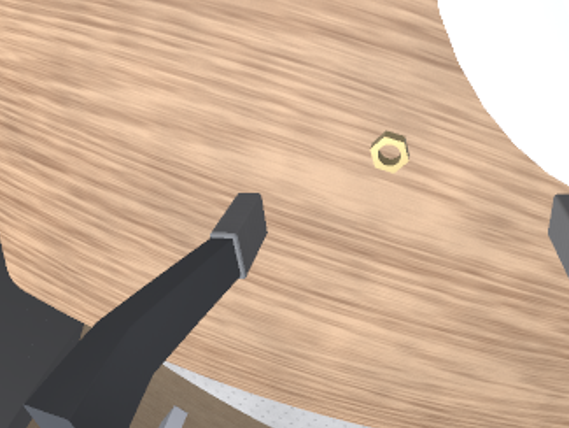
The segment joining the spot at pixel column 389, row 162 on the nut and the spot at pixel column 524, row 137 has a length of 2.5 in.
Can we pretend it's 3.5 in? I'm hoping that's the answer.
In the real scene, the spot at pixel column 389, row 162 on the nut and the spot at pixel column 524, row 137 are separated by 2.5 in, point to point.
